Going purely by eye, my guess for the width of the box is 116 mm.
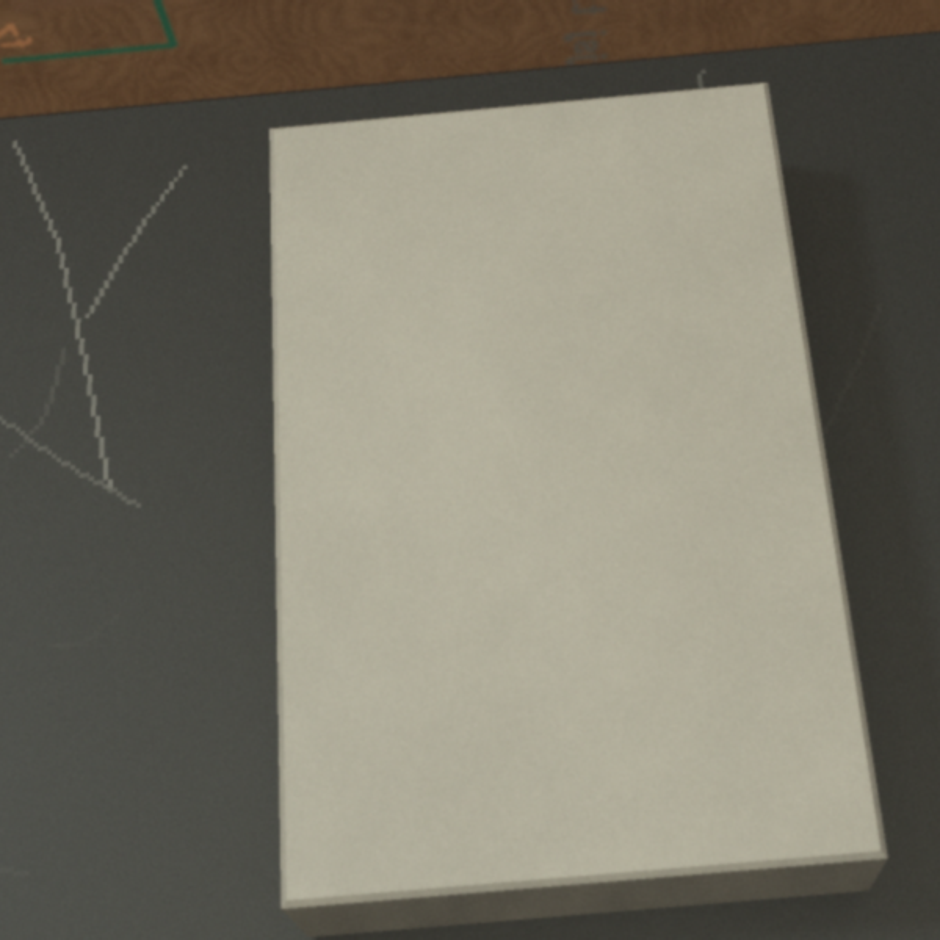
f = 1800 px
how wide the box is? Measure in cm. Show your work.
Depth ~ 23.7 cm
Edges: (275, 531), (830, 485)
Apparent size = sqrt((830 - 275)**2 + (531 - 485)**2) = 557 px
Actual size = depth * apparent size / focal length = 23.7 * 557 / 1800 = 7.3 cm
